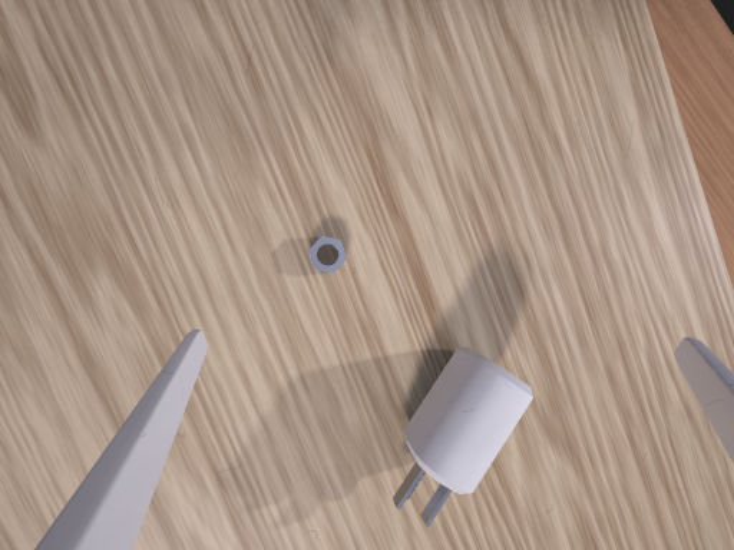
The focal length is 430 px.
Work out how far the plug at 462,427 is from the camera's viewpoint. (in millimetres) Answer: ~145 mm.
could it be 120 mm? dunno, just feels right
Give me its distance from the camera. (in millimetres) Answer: ~145 mm.
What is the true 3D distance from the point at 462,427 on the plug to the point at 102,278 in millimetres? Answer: ~138 mm.
